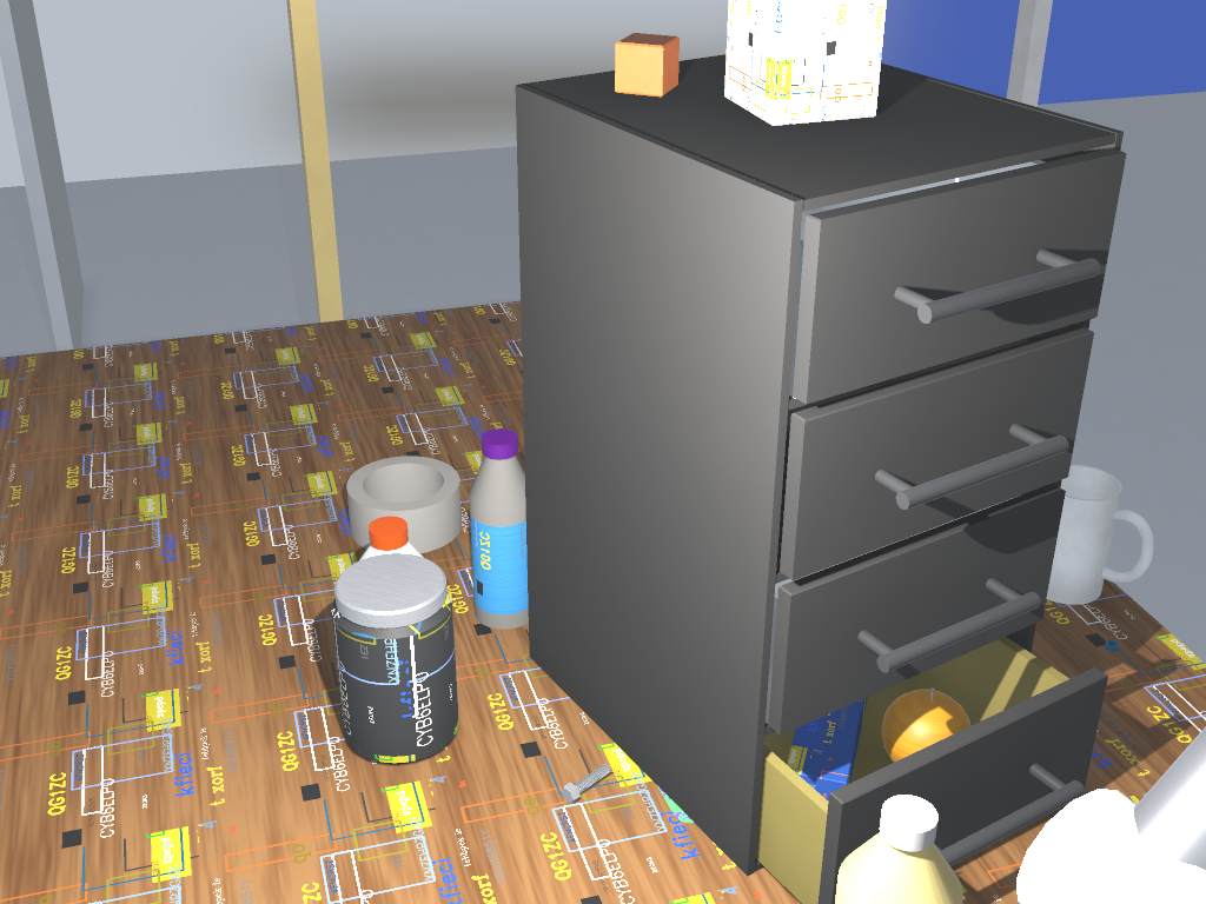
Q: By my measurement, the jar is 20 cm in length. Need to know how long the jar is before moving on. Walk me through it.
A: Actual size = 20.0 cm, as given
So the length is 20.0 cm.
